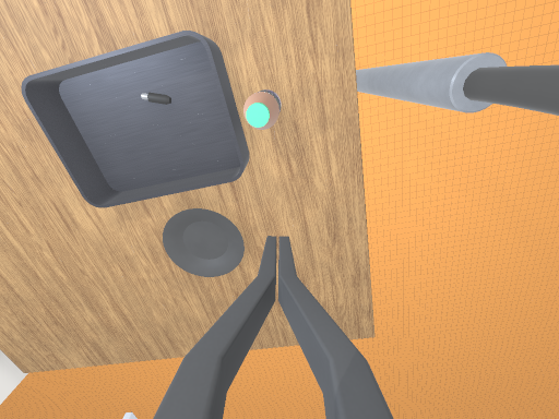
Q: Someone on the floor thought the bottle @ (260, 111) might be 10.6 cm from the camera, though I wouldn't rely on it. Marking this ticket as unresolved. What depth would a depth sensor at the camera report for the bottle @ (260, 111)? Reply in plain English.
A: The range from the camera to the bottle @ (260, 111) is 33.9 cm.
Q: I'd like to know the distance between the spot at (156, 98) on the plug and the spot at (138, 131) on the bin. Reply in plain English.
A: A straight line from the spot at (156, 98) on the plug to the spot at (138, 131) on the bin would be 8.3 cm long.
